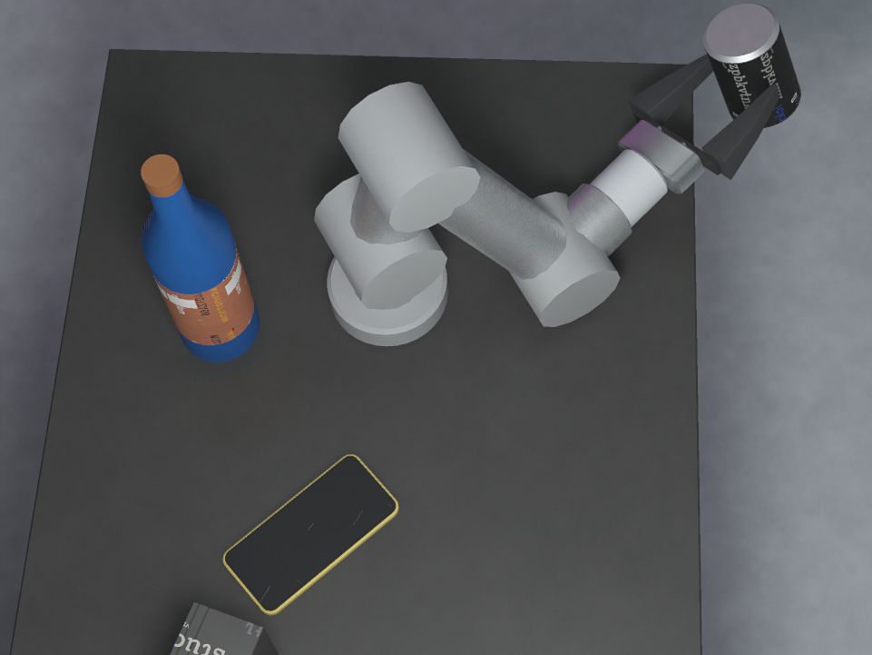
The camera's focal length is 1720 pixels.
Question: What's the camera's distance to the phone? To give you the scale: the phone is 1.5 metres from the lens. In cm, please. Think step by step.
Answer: Depth ≈ 150.0 cm, as given
Answer: 150.0 cm
